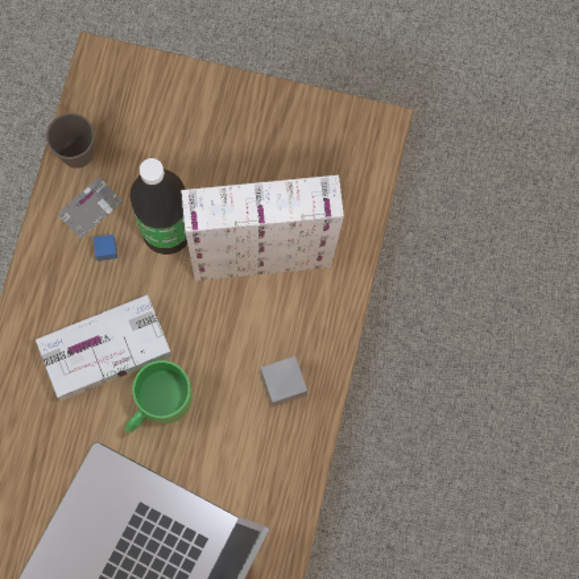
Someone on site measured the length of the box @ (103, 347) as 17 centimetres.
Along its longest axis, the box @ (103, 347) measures 17 centimetres.
